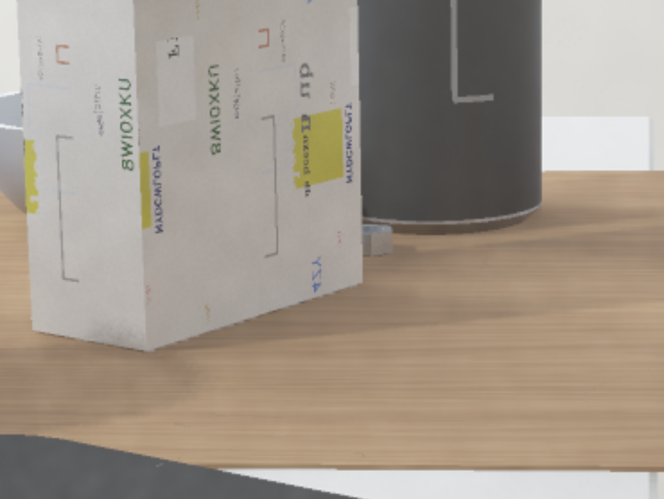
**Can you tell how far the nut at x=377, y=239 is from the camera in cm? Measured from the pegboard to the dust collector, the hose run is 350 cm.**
72.5

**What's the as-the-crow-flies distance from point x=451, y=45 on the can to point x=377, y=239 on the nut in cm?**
6.2

